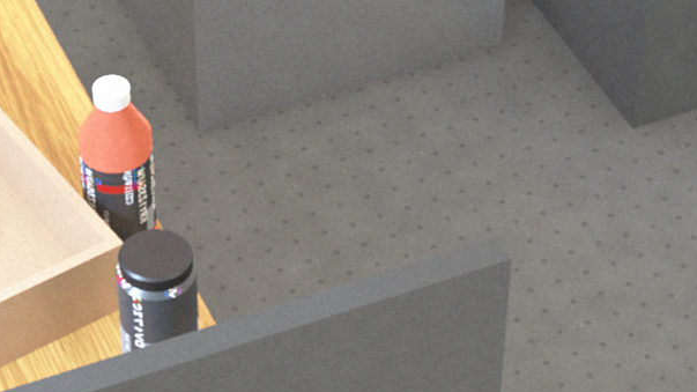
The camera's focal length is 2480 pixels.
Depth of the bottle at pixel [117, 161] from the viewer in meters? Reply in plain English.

Roughly 2.07 m from the viewpoint.

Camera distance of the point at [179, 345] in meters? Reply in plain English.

Approximately 1.39 m.

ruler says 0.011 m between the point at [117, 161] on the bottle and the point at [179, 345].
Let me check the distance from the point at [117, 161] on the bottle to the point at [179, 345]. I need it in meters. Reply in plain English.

That 0.011 m doesn't fit this picture. I'd estimate 0.7 m.

